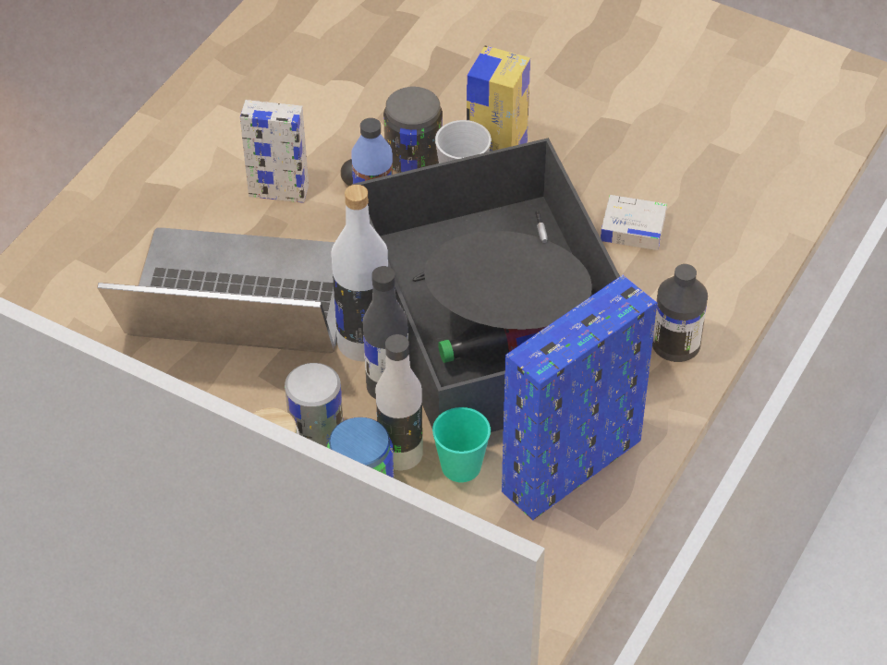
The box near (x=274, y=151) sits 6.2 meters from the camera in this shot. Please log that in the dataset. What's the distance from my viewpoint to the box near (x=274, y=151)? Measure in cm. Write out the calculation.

Distance from the camera = 620.0 cm (your figure)
There's nothing to calculate: the depth is 620.0 cm.
